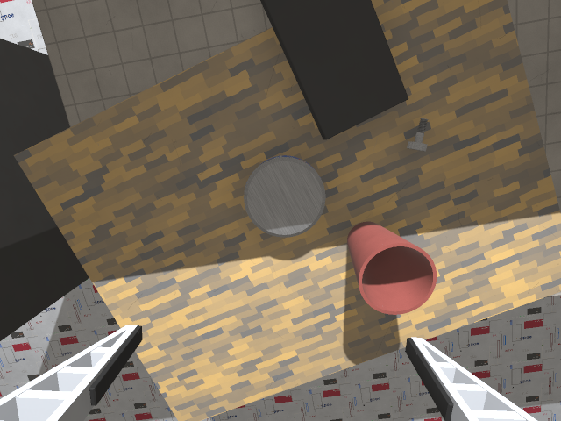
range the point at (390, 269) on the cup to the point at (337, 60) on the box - 22 centimeters
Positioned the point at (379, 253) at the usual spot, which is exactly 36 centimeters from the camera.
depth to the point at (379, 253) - 36 centimeters
